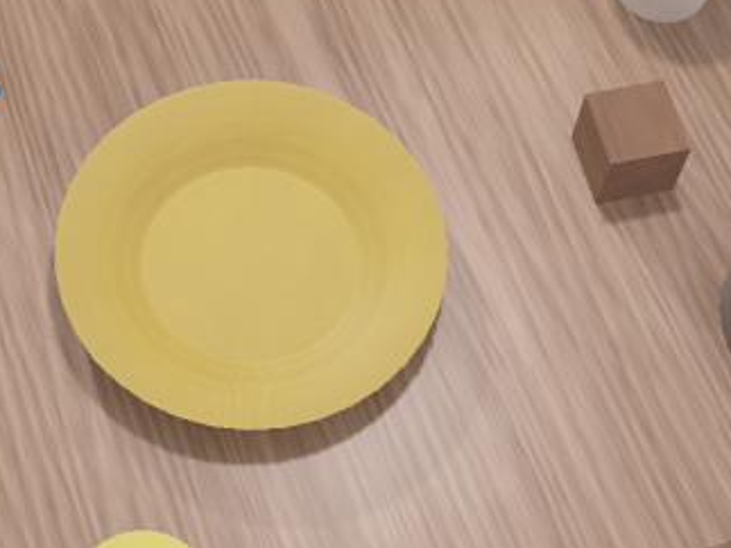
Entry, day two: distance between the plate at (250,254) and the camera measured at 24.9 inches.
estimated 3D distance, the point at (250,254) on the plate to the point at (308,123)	2.2 inches
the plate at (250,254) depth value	24.9 inches
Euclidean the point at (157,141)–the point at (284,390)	4.2 inches
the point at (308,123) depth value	25.6 inches
